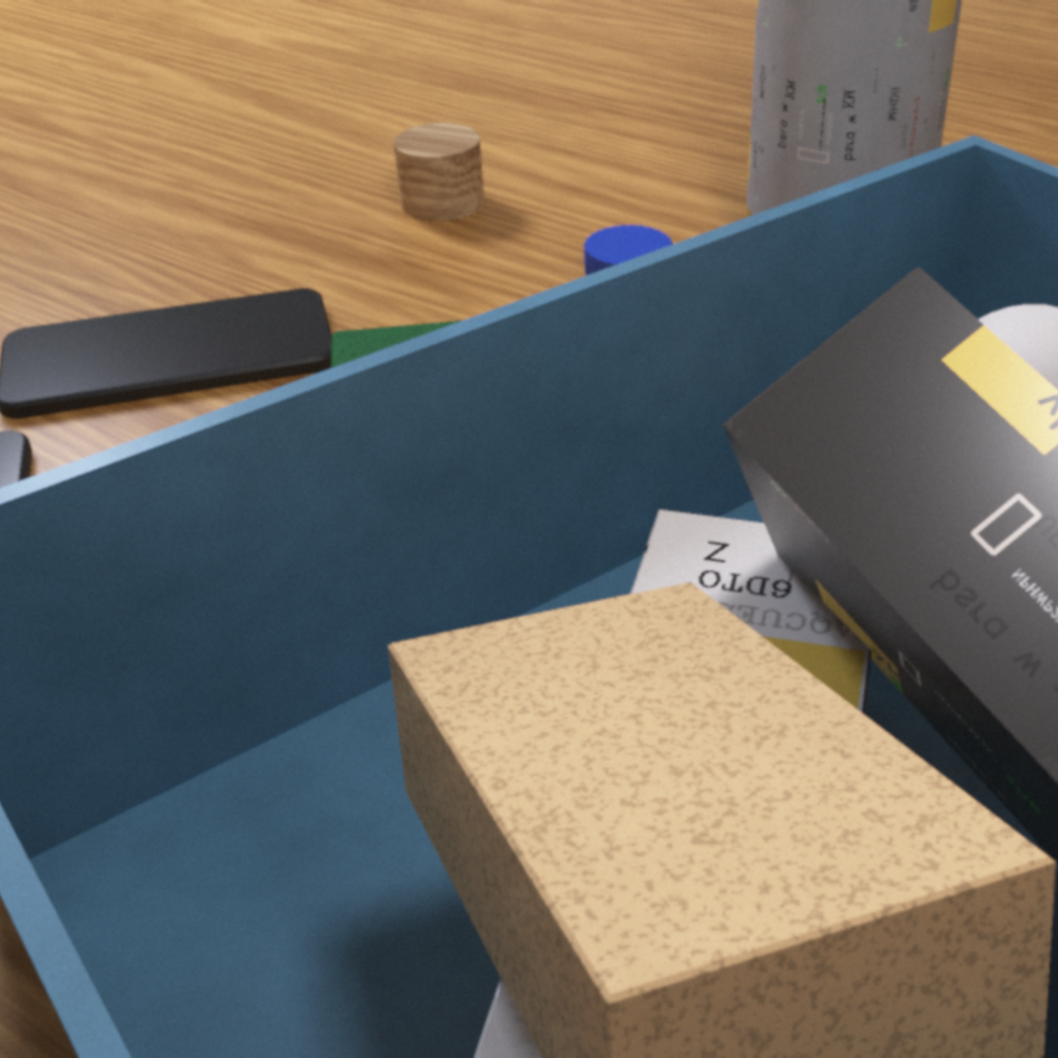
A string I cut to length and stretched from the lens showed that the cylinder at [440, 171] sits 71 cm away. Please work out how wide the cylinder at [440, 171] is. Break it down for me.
Depth ≈ 71.0 cm (your figure)
Edge pixels: (397, 175), (481, 169)
Size in pixels = √((481 - 397)² + (175 - 169)²) = 84 px
Focal length ≈ 1350 px
True size = depth × size in pixels / focal length = 71.0 × 84 / 1350 = 4.4 cm
